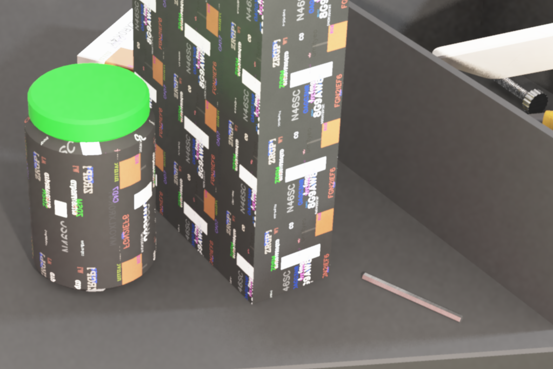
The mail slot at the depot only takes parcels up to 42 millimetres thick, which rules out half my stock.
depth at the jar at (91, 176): 837 millimetres.
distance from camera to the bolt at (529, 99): 1072 millimetres.
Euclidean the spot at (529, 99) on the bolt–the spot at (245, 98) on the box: 326 millimetres.
